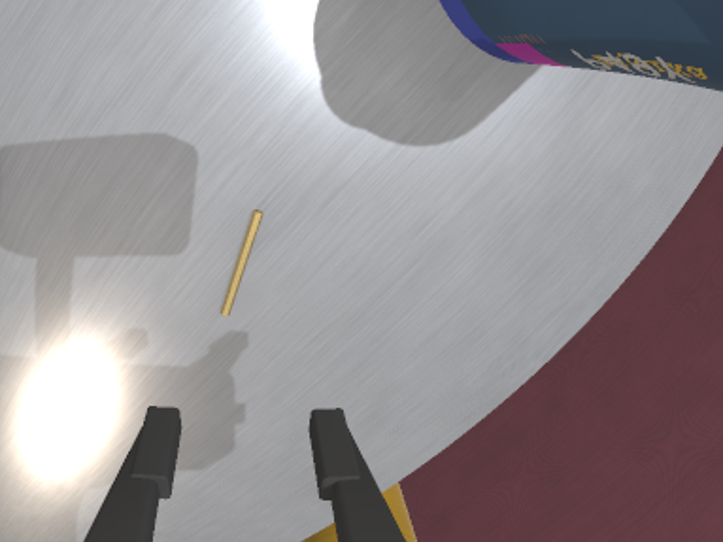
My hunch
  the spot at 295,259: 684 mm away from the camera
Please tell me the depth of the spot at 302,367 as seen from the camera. 180 mm
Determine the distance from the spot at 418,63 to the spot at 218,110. 69 mm
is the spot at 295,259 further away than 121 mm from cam Yep
